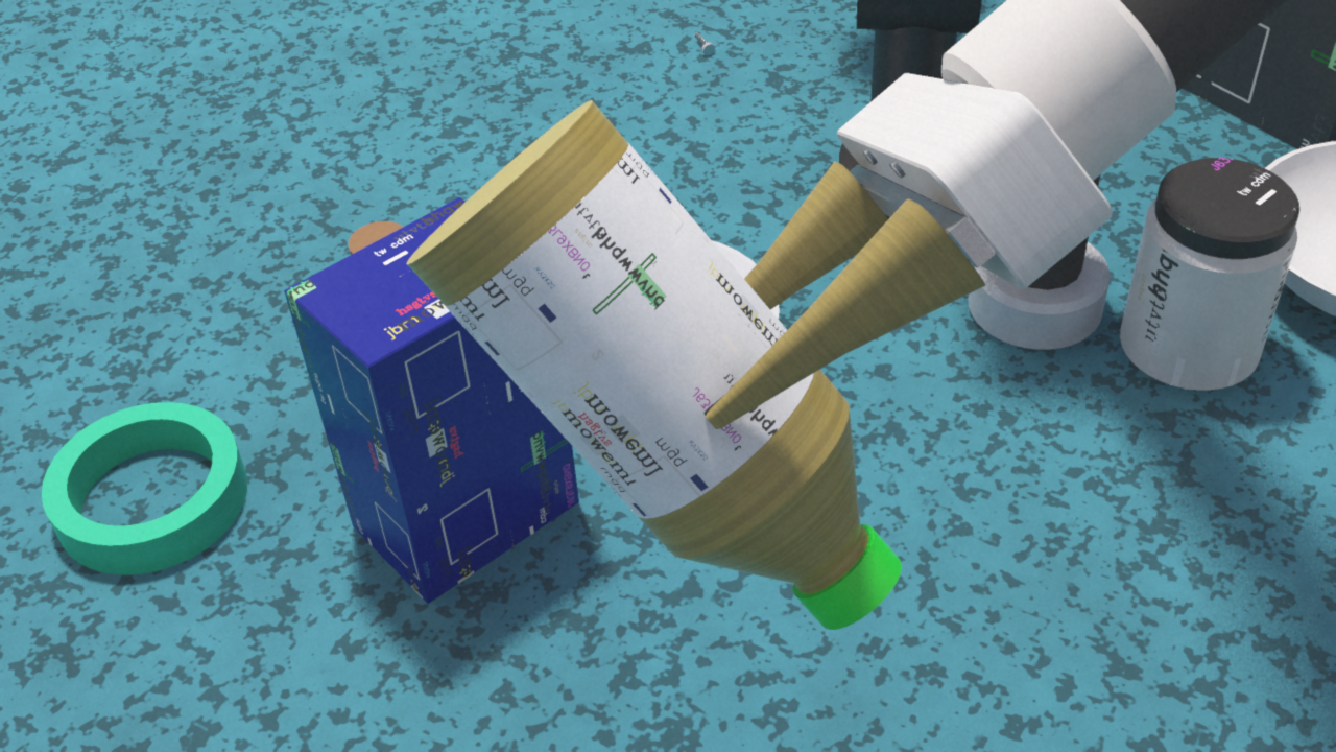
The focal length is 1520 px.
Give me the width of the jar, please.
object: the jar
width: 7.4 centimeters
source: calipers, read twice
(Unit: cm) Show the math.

Actual size = 7.4 cm (your figure)
No estimate is needed, so the answer is 7.4 cm.
